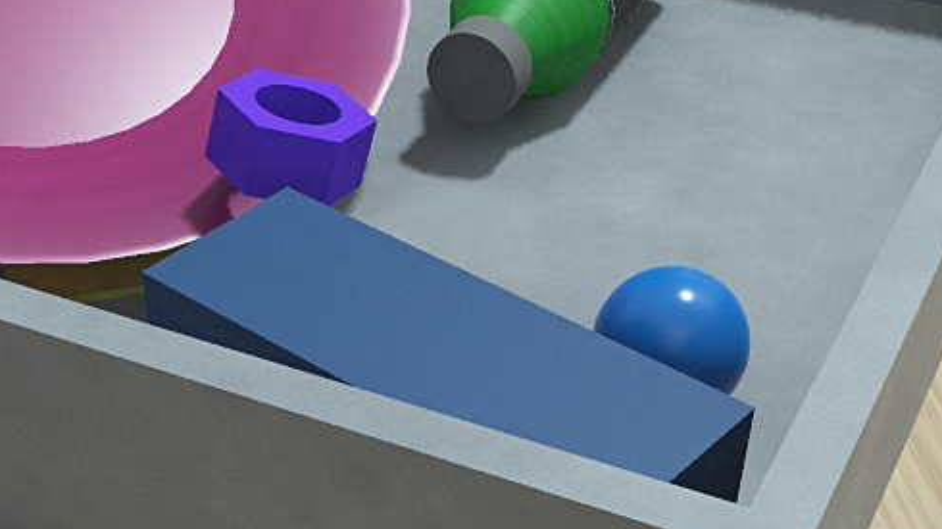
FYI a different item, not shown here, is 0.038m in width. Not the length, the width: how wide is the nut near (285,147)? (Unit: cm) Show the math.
Distance ≈ 47.7 cm
Opposite edges: (212, 124), (367, 155)
Apparent size = √((367 - 212)² + (155 - 124)²) = 158 px
Focal length ≈ 1760 px
Actual size = distance · apparent size / focal length = 47.7 · 158 / 1760 = 4.3 cm
